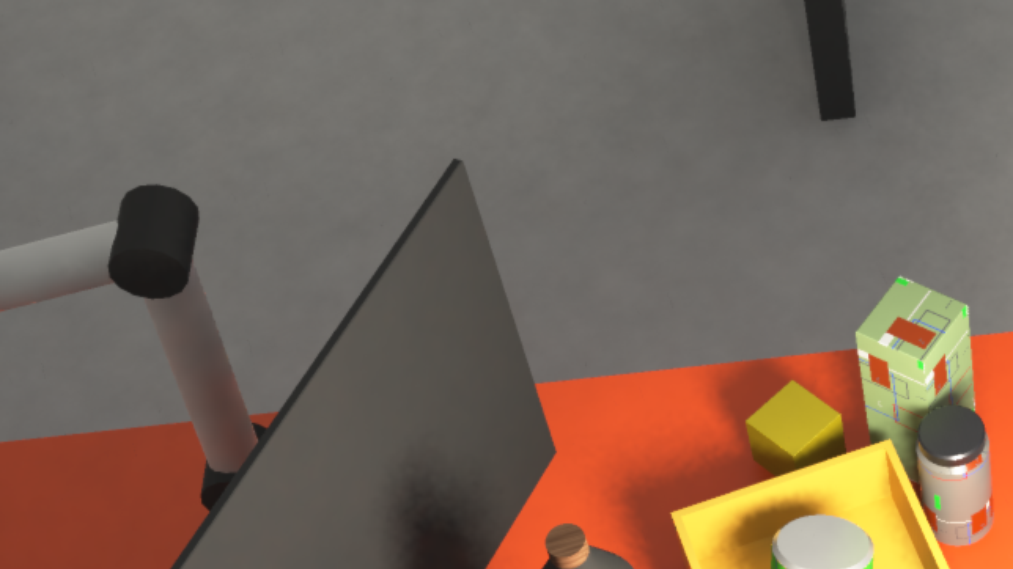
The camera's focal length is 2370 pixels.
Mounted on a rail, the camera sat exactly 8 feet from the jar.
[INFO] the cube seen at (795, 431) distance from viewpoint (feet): 8
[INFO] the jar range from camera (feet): 8
